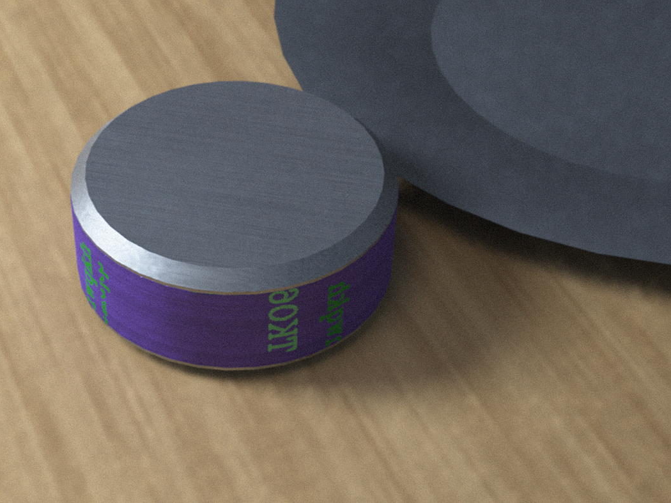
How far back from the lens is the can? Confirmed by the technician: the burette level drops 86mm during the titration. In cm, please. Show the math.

True size: about 8.2 cm
Endpoints: (71, 212), (394, 238)
Size in the image = sqrt((394 - 71)^2 + (238 - 212)^2) = 324 px
Focal length: about 1500 px
Distance = focal length * true size / size in the image = 1500 * 8.2 / 324 = 38.0 cm
